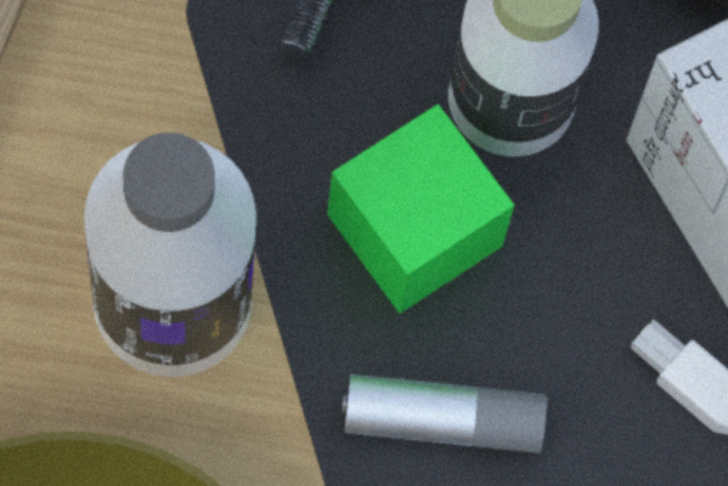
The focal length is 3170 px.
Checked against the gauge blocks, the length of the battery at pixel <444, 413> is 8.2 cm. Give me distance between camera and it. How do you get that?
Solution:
True size ≈ 8.2 cm, as given
Endpoints: (342, 402), (545, 423)
Size in the image = sqrt((545 - 342)^2 + (423 - 402)^2) = 204 px
Depth = focal length * true size / size in the image = 3170 * 8.2 / 204 = 127.4 cm
